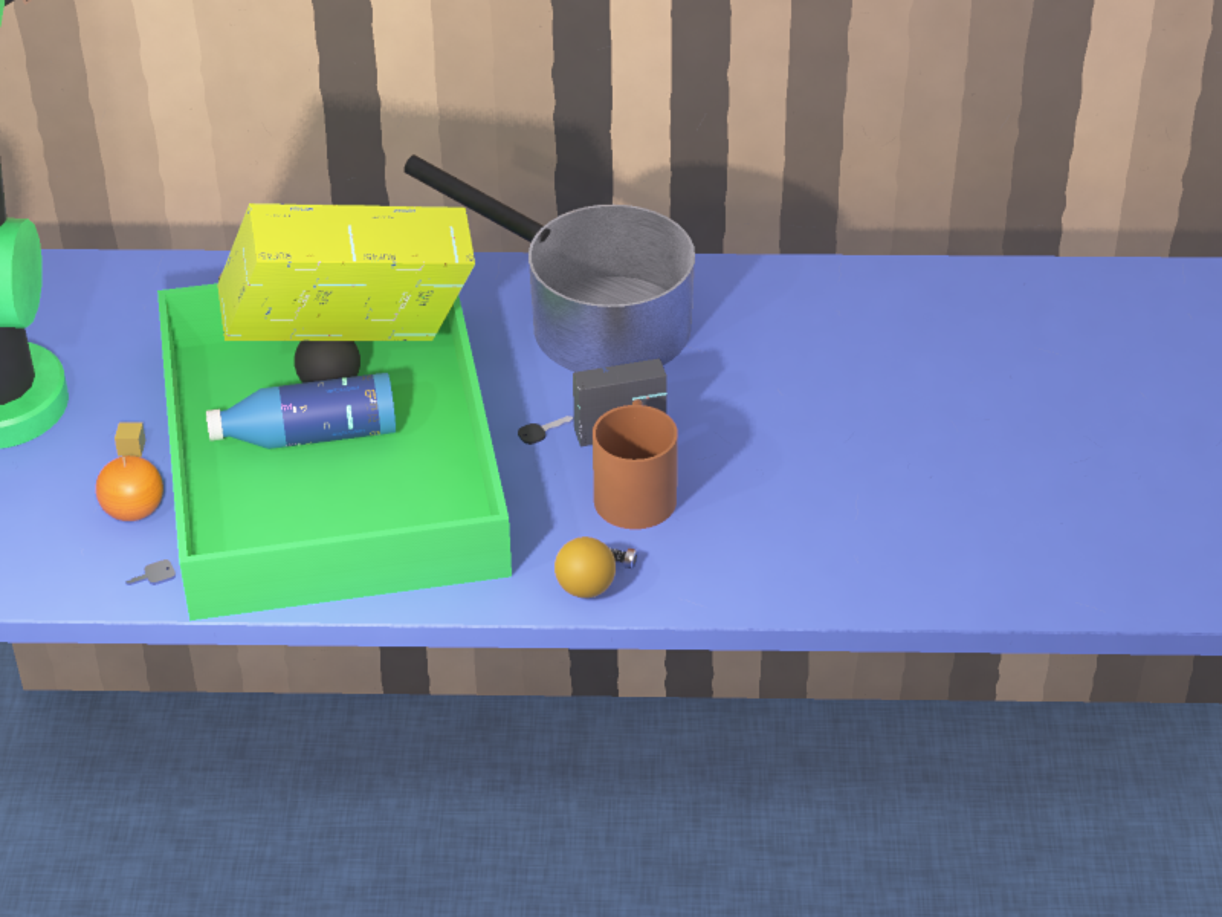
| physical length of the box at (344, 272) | 0.8 ft |
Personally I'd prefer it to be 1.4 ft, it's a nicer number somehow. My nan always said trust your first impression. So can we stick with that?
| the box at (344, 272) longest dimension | 0.8 ft |
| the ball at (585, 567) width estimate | 0.2 ft |
